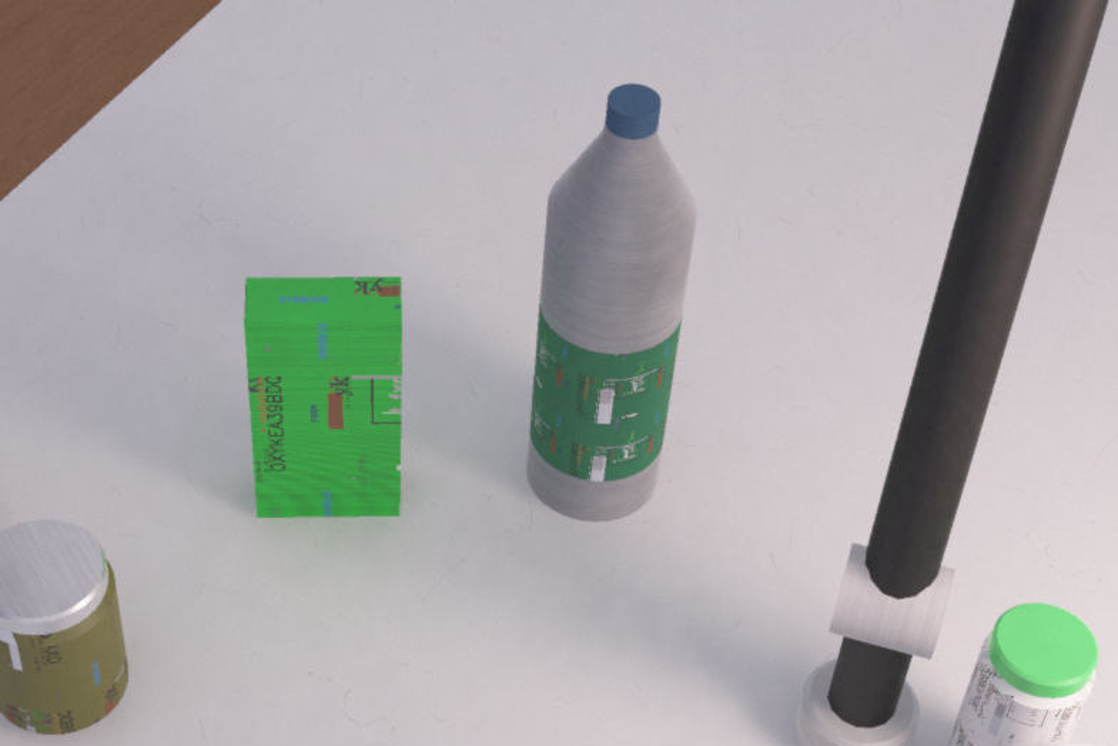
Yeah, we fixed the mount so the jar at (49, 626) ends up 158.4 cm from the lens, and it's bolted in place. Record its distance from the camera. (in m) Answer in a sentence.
That's given as 1.584 m.
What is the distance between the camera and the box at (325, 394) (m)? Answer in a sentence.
It's 1.735 m away.
